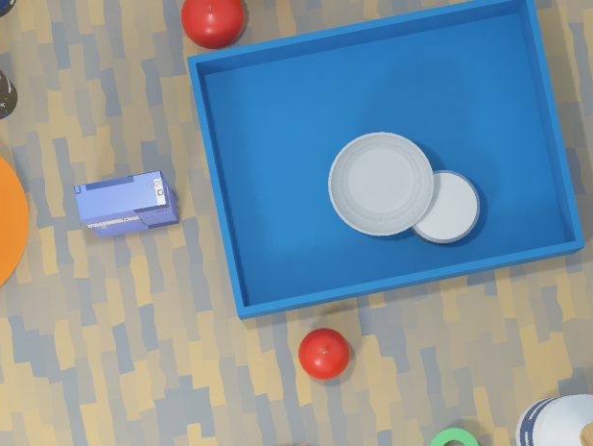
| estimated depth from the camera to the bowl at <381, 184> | 1.94 meters |
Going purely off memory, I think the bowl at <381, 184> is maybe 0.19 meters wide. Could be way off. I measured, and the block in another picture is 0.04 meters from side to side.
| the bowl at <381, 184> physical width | 0.12 meters |
